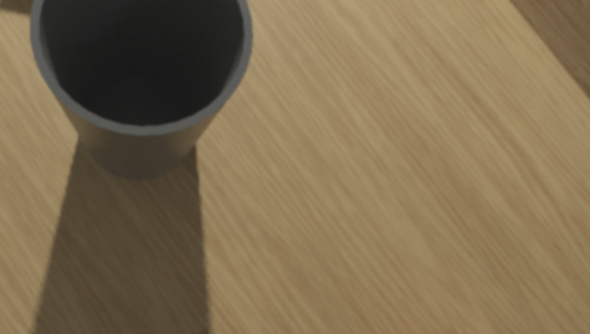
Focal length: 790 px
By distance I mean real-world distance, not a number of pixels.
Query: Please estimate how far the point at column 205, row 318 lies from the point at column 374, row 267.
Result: approximately 0.082 meters
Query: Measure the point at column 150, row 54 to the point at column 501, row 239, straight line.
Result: approximately 0.186 meters
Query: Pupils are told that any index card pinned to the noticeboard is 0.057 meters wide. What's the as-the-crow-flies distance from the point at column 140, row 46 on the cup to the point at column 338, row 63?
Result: approximately 0.102 meters
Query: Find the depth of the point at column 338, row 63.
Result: approximately 0.391 meters
